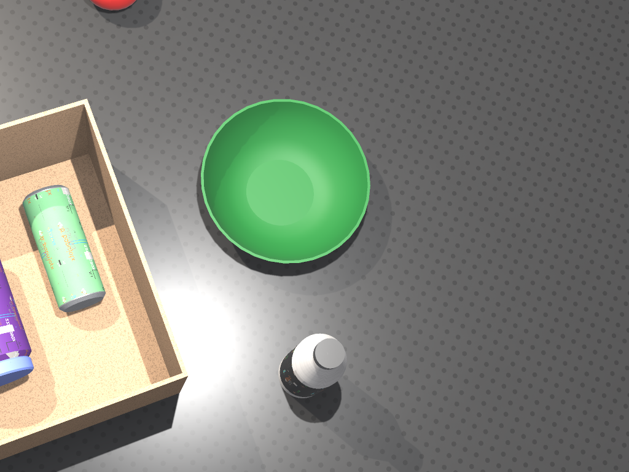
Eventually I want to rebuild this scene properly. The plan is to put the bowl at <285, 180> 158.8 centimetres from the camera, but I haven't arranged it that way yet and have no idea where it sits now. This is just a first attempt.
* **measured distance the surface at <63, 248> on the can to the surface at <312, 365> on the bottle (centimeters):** 30.6
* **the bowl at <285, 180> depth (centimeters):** 132.8
